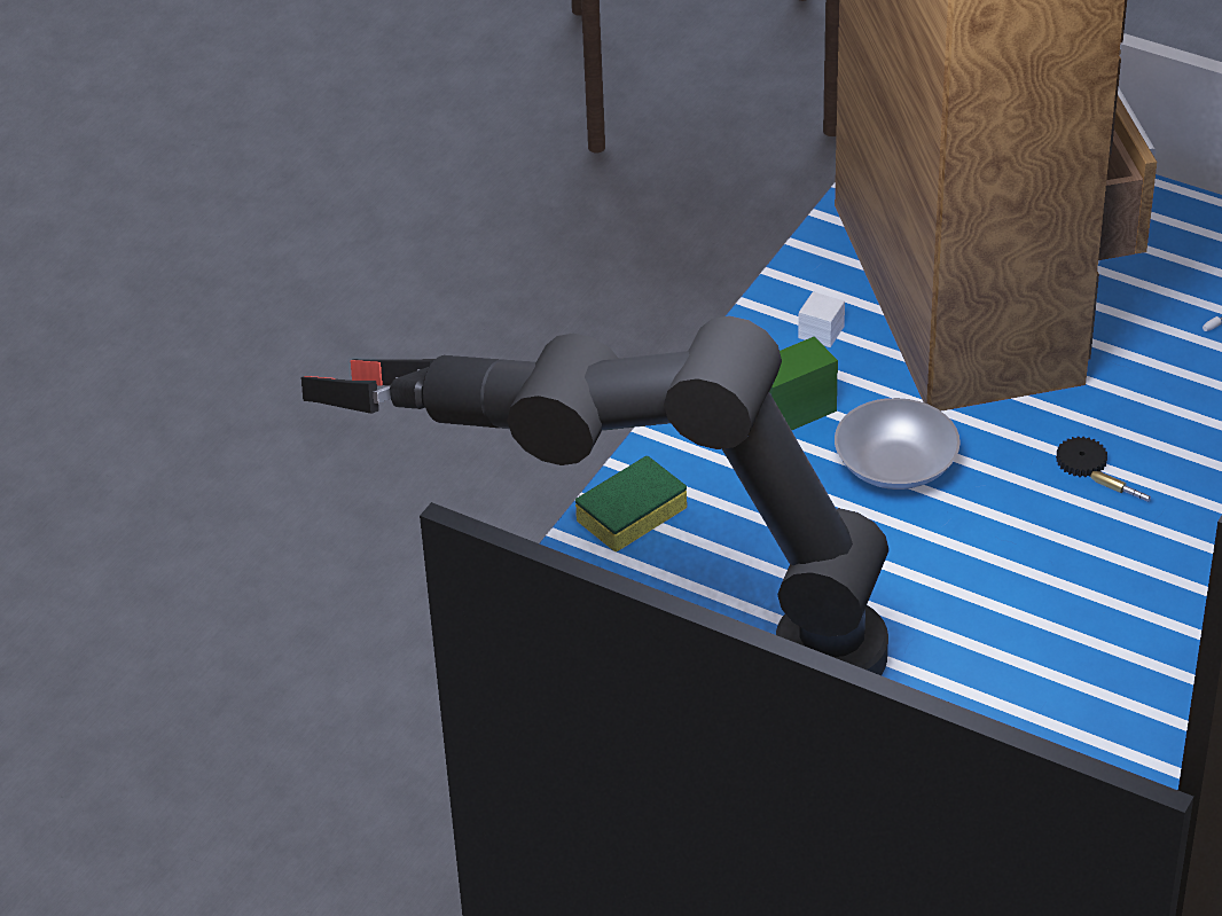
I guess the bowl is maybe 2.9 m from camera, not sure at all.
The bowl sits 3.1 m from the camera.
